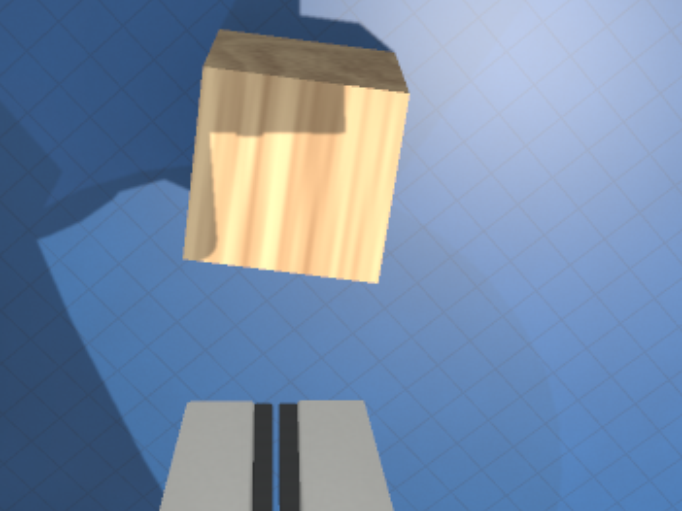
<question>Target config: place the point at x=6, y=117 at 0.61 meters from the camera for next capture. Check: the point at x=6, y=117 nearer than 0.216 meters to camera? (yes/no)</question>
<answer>No</answer>
